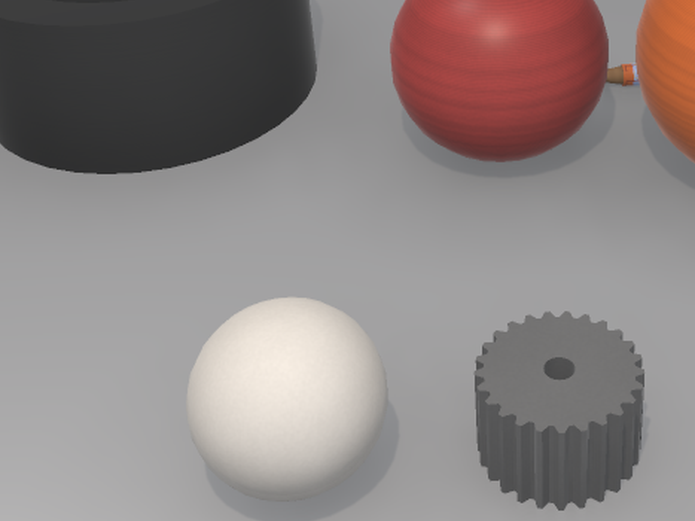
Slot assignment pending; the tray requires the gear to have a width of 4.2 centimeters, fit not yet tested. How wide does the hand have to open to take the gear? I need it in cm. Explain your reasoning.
Distance ≈ 24.3 cm
Endpoints: (476, 410), (642, 410)
Span in pixels = 642 − 476 = 166 px
Focal length ≈ 1210 px
Actual span = distance × span in pixels / focal length = 24.3 × 166 / 1210 = 3.3 cm
